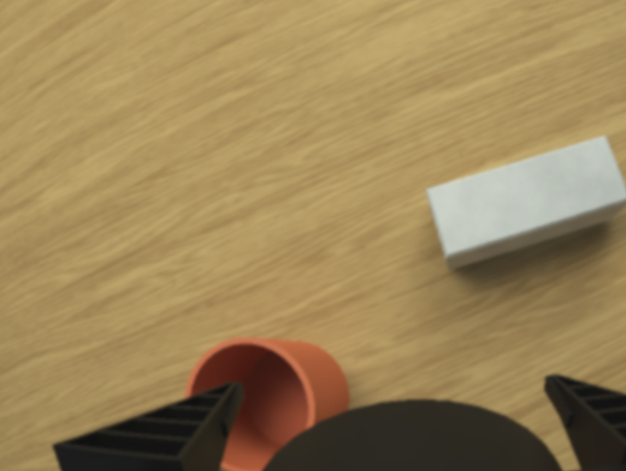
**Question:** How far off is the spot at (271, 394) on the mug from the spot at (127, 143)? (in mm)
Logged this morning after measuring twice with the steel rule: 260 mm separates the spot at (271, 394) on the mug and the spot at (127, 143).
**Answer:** 260 mm, going by the figure you gave.

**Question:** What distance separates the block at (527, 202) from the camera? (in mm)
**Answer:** That's 321 mm.

